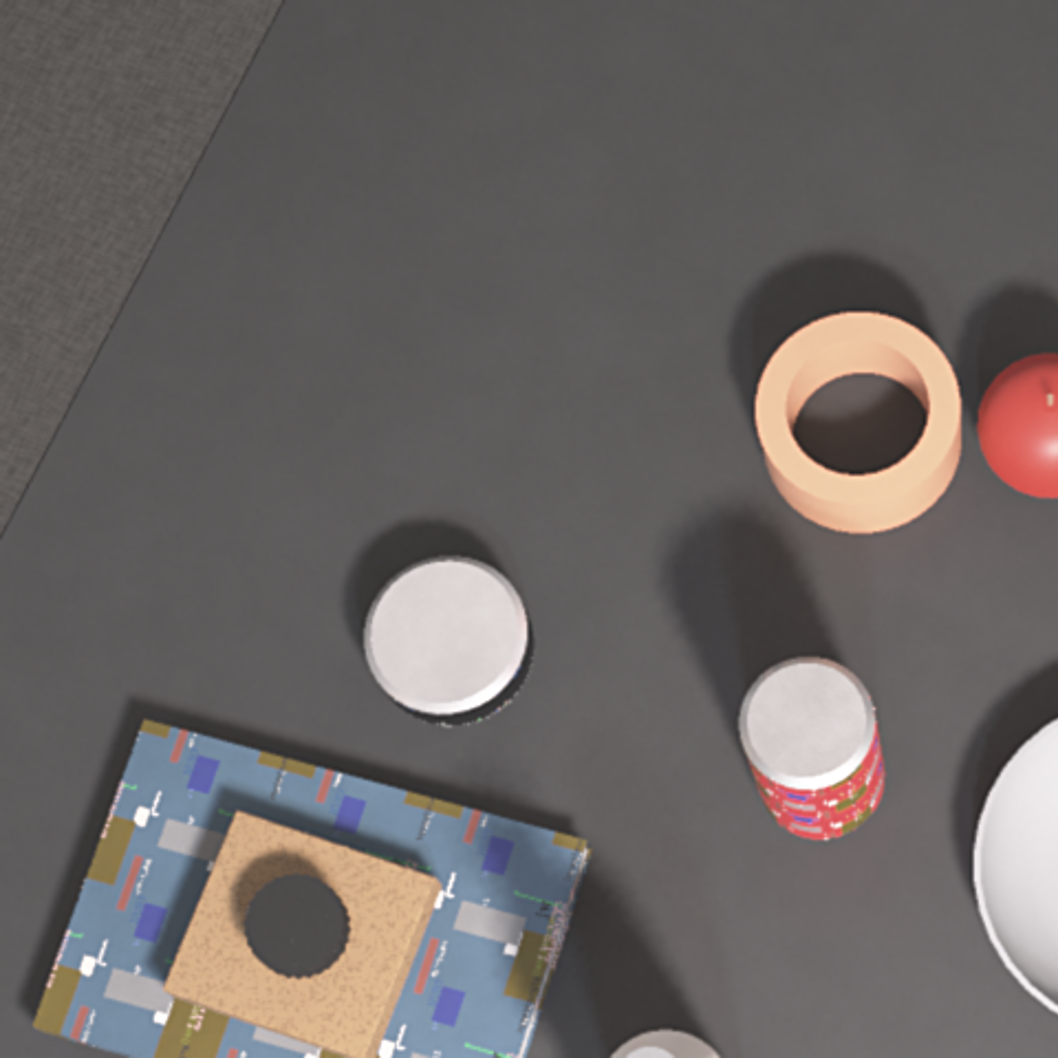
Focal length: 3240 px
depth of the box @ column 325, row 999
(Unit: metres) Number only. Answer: 1.62
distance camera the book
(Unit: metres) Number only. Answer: 1.67
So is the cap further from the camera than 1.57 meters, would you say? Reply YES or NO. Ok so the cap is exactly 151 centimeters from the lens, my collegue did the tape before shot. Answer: NO
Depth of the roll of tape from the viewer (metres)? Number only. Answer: 1.63
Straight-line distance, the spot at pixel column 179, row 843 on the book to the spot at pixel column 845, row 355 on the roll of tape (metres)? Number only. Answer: 0.4
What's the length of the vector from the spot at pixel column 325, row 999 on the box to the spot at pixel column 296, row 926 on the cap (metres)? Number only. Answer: 0.04
